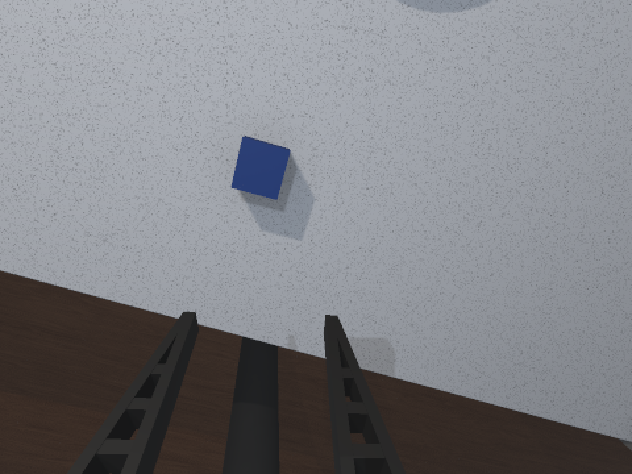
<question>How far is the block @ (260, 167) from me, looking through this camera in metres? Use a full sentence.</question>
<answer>The camera is separated from the block @ (260, 167) by 0.237m.</answer>
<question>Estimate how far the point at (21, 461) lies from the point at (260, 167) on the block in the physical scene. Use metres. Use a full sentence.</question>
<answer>The direct distance between the point at (260, 167) on the block and the point at (21, 461) works out to 1.611m.</answer>
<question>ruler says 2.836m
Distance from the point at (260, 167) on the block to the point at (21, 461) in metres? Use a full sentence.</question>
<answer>Between the point at (260, 167) on the block and the point at (21, 461), the distance is 2.836m.</answer>
